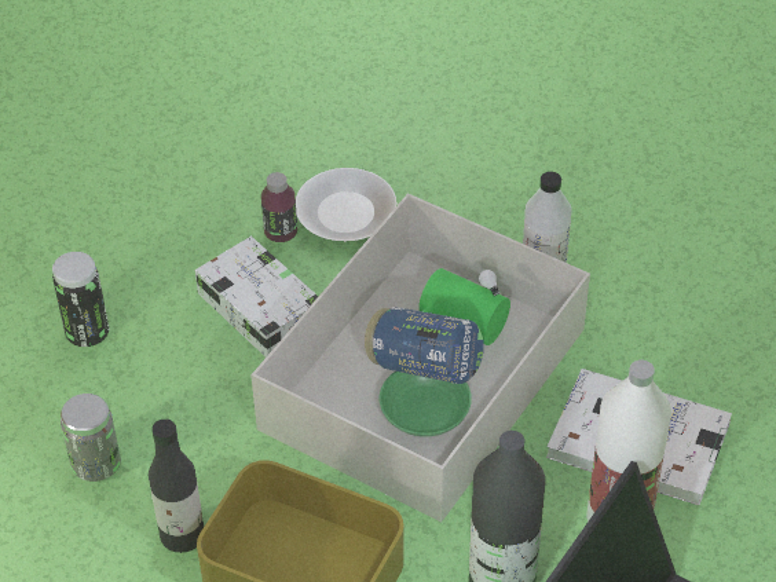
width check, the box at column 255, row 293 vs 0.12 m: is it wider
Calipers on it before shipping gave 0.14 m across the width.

yes

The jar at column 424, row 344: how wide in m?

0.1 m wide.

